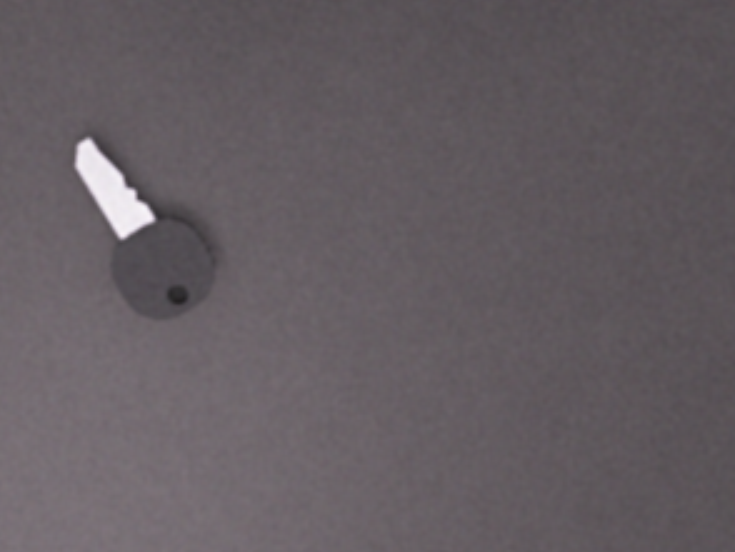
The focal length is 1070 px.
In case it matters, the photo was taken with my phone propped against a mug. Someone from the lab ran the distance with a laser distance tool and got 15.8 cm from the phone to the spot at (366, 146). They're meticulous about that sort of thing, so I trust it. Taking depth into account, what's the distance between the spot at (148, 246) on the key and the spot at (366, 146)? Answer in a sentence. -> The vector from the spot at (148, 246) on the key to the spot at (366, 146) has a length of 3.5 cm.
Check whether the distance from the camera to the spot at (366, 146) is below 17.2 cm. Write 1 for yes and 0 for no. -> 1
